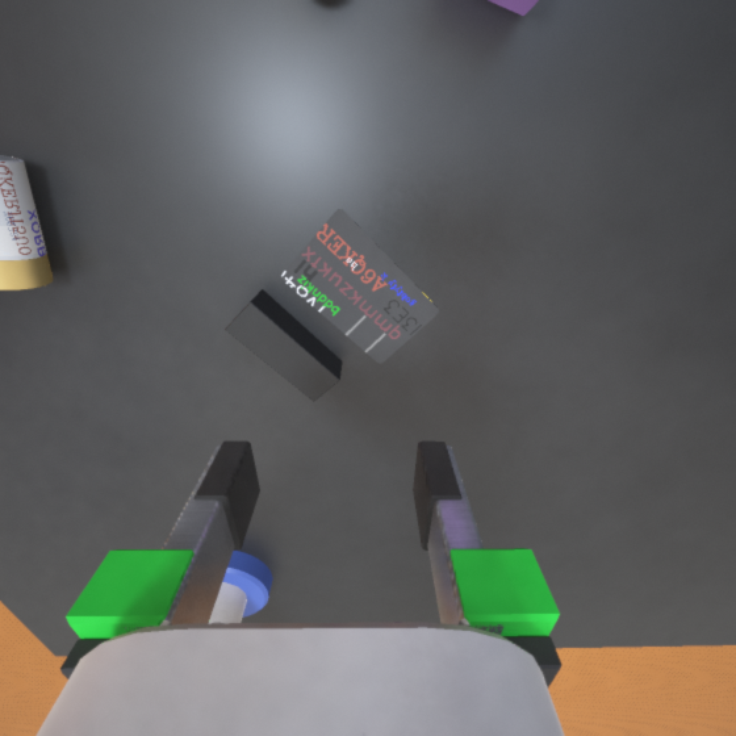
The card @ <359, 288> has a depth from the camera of 21.1 cm.
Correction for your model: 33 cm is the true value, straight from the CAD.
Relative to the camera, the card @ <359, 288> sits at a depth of 33 cm.
